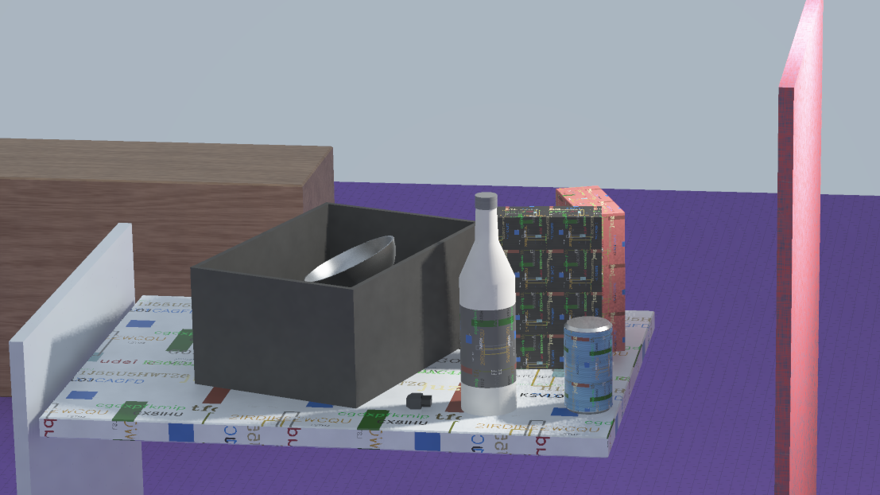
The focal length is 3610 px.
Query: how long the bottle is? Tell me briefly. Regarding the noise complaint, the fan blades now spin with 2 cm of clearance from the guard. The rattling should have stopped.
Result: Roughly 31 cm.
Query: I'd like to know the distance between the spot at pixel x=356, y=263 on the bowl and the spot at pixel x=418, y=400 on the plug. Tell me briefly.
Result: Somewhere around 36 cm.
